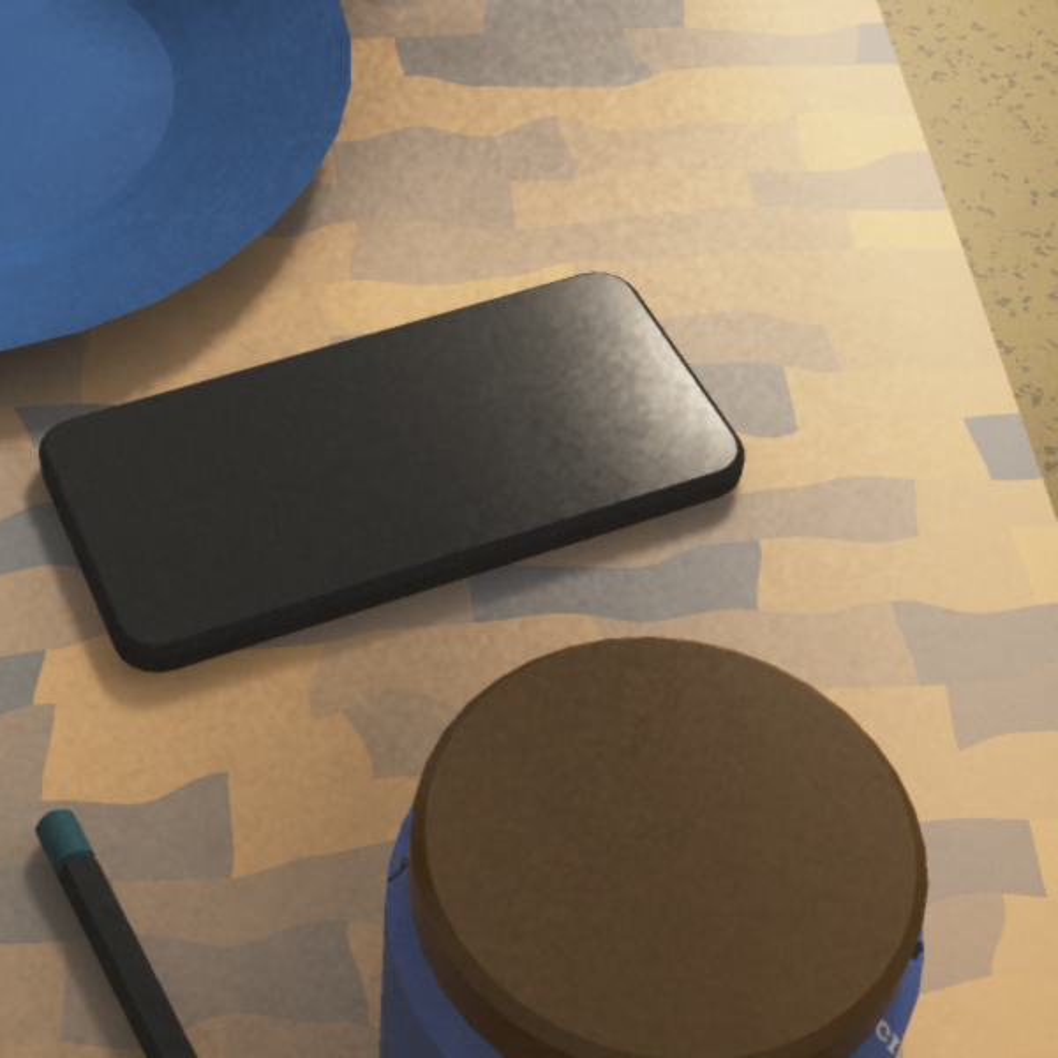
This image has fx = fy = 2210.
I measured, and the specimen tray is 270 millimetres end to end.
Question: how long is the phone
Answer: 141 millimetres

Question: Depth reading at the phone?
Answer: 468 millimetres

